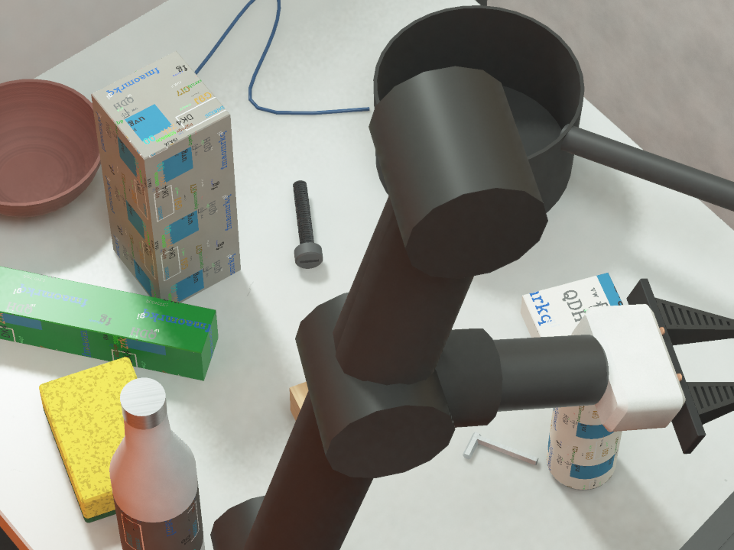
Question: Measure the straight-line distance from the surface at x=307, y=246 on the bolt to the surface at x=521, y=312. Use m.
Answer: 0.18 metres

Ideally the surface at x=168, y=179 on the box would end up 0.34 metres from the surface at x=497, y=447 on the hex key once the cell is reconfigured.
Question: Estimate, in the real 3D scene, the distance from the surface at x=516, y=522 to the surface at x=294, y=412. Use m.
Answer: 0.19 metres

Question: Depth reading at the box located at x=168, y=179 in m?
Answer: 1.72 metres

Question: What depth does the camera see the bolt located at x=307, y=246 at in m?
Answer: 1.86 metres

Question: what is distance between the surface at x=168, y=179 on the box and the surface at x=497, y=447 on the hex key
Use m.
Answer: 0.32 metres

